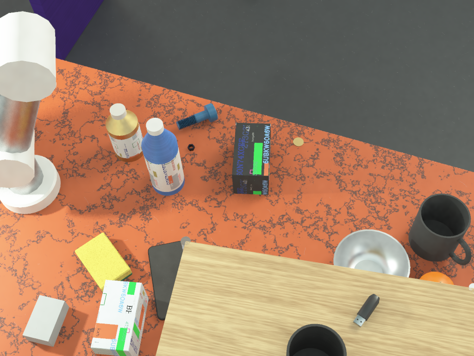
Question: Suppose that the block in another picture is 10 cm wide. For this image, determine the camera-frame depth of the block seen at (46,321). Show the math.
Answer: Actual size ≈ 5.6 cm
Opposite edges: (31, 314), (61, 326)
Size in pixels = √((61 - 31)² + (326 - 314)²) = 32 px
Focal length ≈ 640 px
Distance = focal length · actual size / size in pixels = 640 · 5.6 / 32 = 112.0 cm
